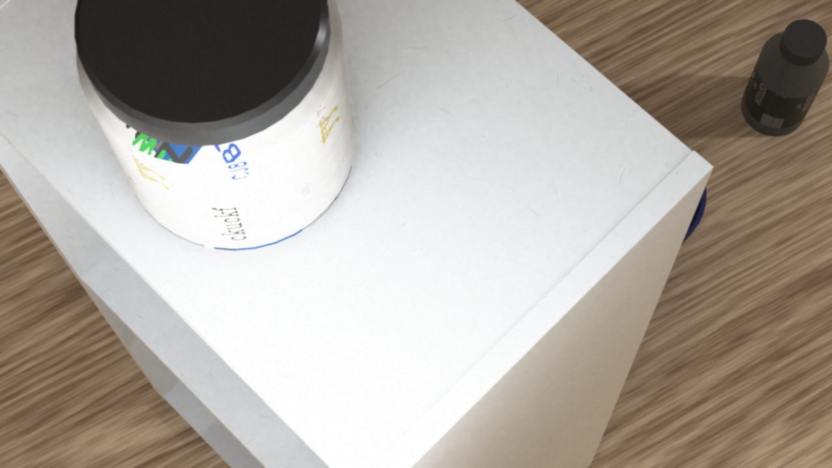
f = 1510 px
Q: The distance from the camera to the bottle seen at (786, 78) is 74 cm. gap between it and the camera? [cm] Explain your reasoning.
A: Depth = 74.0 cm (as stated)
No estimate is needed, so the answer is 74.0 cm.
